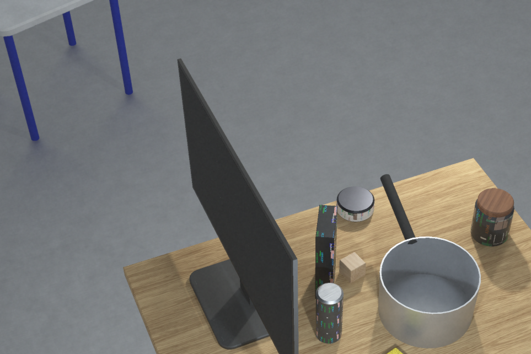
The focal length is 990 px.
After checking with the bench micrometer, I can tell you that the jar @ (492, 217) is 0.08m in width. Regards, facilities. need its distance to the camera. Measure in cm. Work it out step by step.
True size ≈ 8.0 cm (your figure)
Edge pixels: (473, 213), (511, 221)
Apparent size = √((511 − 473)² + (221 − 213)²) = 39 px
Depth = focal length × true size ÷ apparent size = 990 × 8.0 ÷ 39 = 203.1 cm
